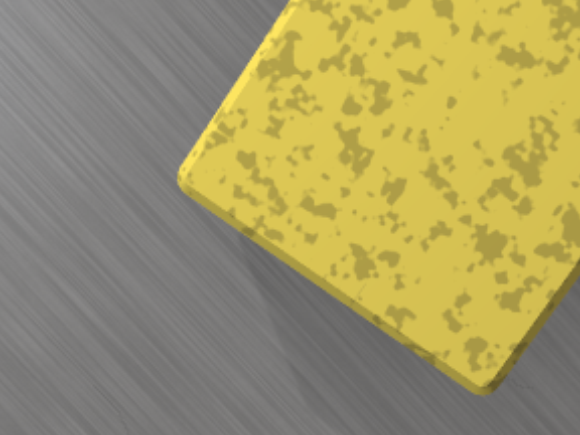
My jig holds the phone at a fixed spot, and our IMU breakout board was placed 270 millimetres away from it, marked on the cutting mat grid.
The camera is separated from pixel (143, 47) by 222 millimetres.
